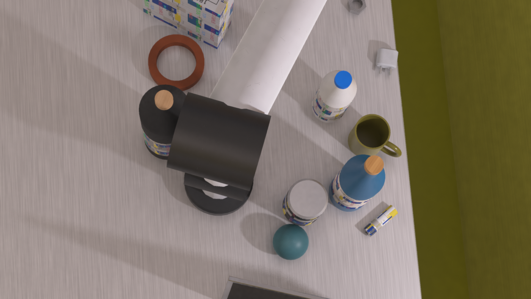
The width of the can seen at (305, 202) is 7 cm.
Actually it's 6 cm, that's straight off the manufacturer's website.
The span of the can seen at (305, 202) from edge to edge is 6 cm.
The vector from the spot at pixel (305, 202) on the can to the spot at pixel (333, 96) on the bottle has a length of 16 cm.
